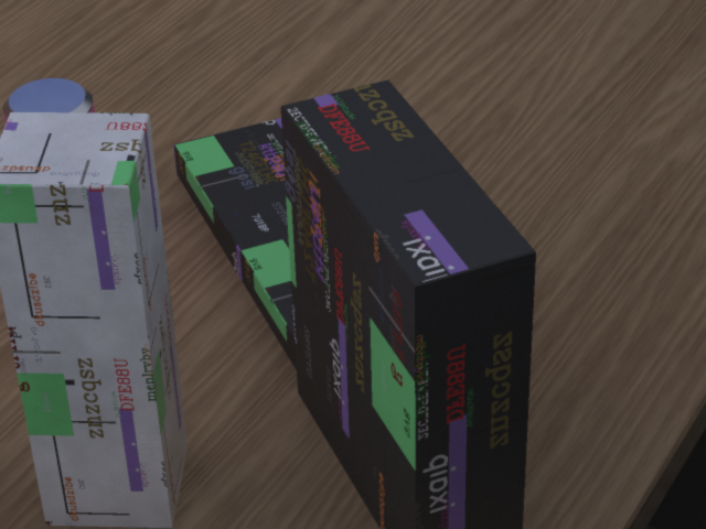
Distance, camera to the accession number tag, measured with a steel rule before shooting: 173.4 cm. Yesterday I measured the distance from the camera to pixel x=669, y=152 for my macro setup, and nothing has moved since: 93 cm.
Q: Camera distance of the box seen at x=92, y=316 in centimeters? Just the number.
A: 64.9
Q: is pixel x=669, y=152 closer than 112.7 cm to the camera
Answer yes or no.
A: yes
